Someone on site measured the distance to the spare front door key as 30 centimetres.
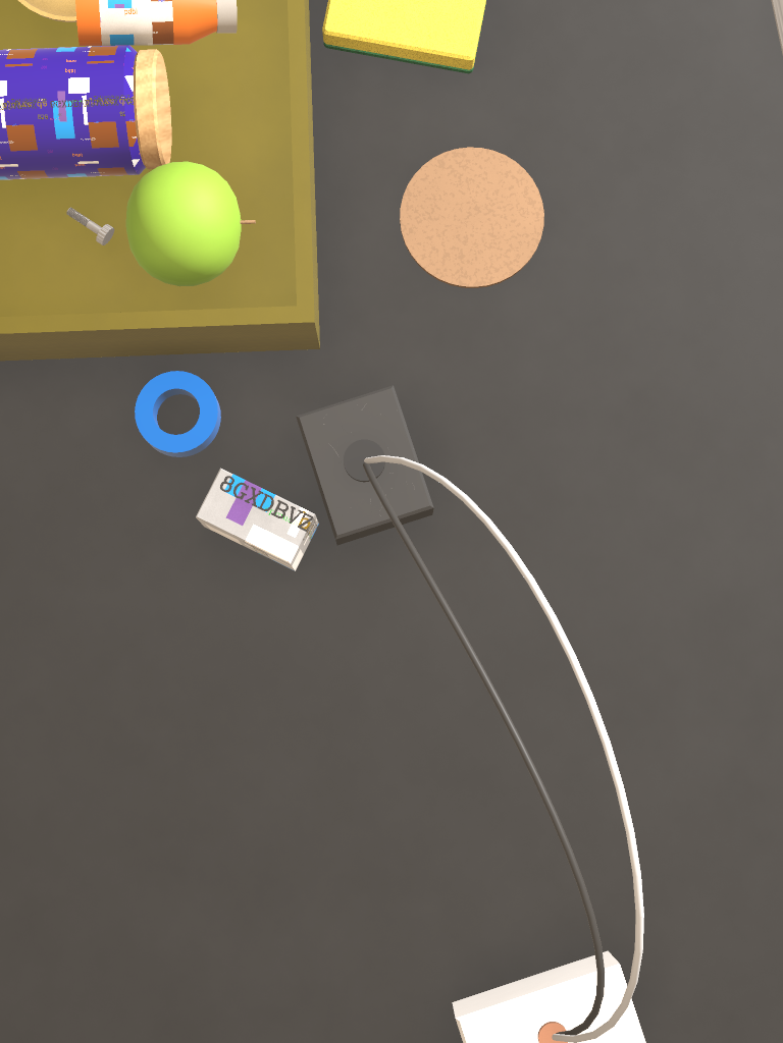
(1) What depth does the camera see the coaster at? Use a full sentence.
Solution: The camera depth at the coaster is 111.5 centimetres.
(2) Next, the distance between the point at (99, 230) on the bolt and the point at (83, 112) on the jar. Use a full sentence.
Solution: The point at (99, 230) on the bolt and the point at (83, 112) on the jar are 9.2 centimetres apart.
